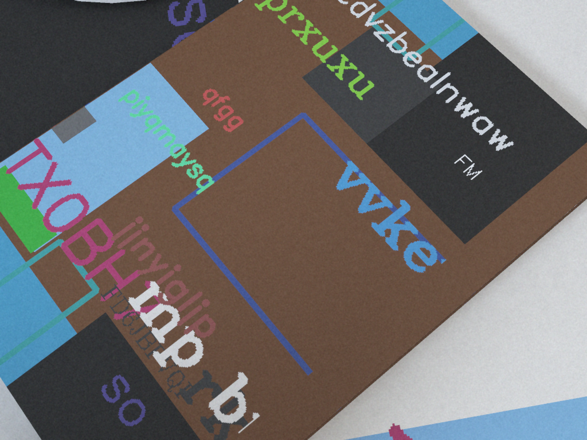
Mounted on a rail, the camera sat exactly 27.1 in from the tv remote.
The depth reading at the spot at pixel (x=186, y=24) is 10.4 in.
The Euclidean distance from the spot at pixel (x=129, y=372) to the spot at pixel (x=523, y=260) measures 4.9 in.
